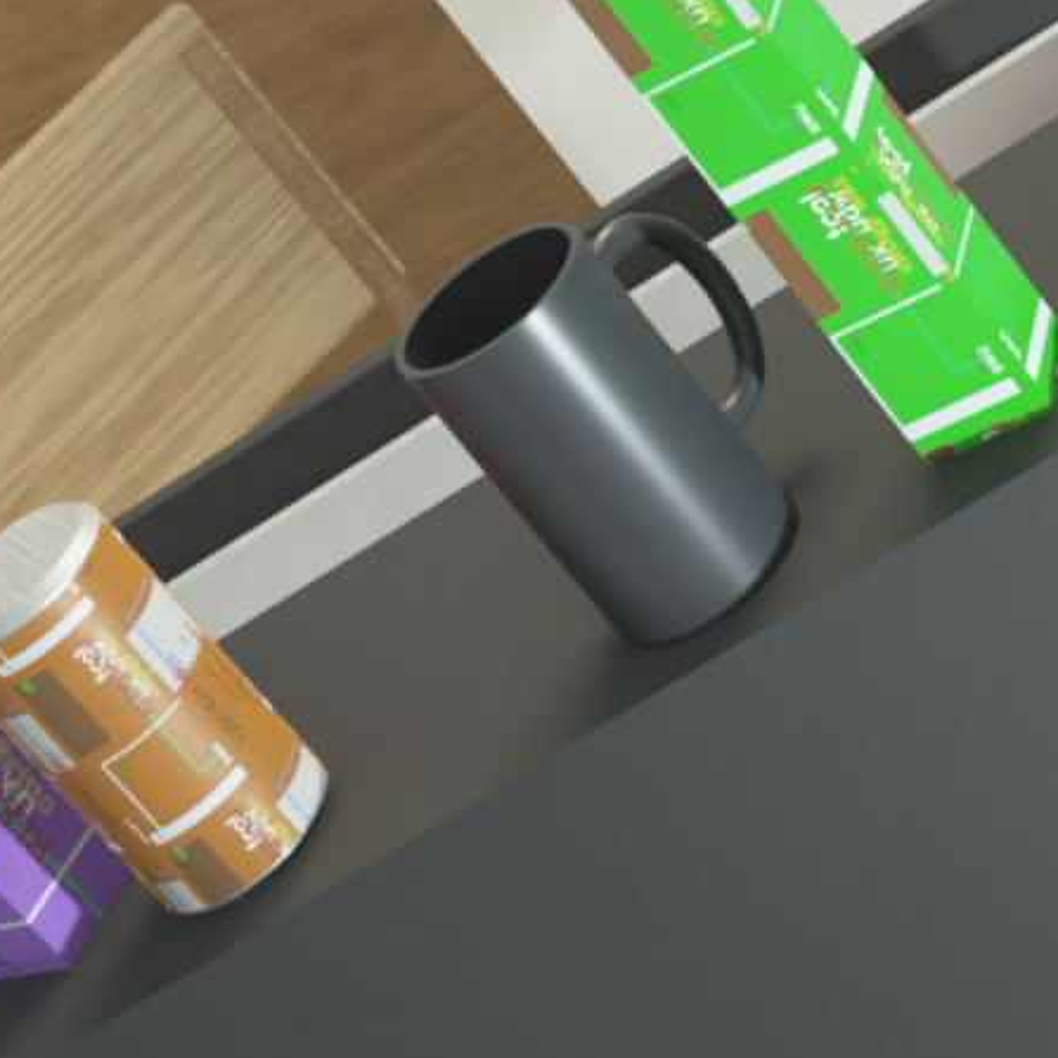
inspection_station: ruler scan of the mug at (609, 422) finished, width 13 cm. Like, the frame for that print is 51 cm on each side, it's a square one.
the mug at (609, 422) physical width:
13 cm
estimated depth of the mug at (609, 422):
145 cm
